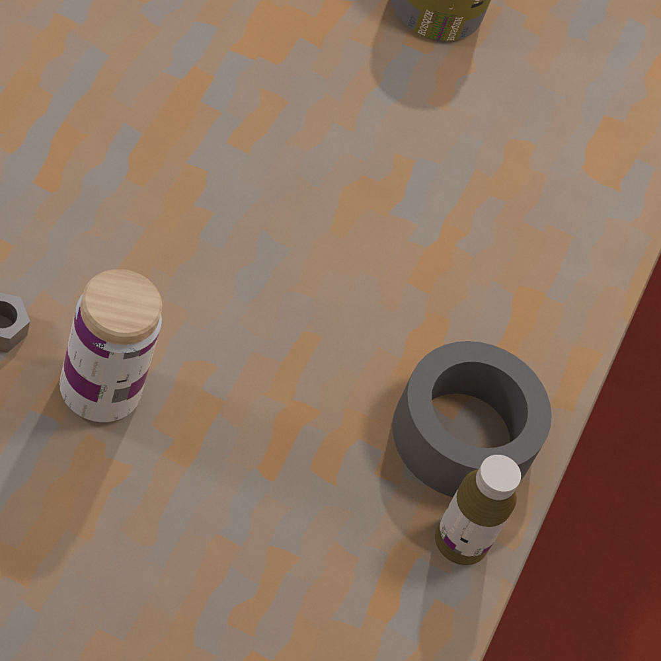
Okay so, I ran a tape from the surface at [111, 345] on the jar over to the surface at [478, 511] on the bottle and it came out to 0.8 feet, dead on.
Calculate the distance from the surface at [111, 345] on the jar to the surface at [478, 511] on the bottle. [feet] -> 0.8
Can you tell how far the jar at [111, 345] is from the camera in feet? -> 4.4
